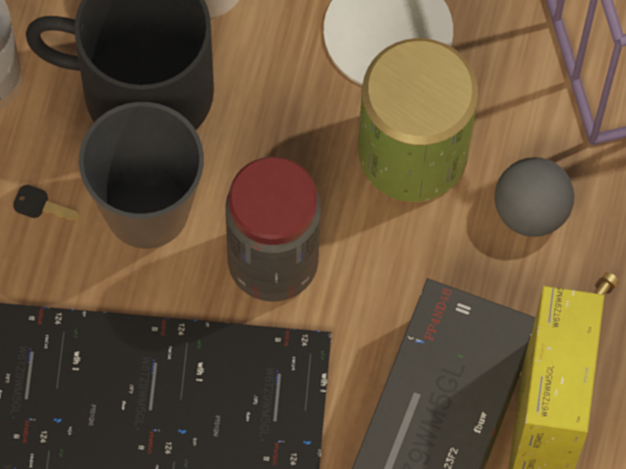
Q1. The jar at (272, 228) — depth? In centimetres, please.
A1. About 183 cm

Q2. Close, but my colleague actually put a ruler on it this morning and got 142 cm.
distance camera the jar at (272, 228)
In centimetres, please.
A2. 142 cm

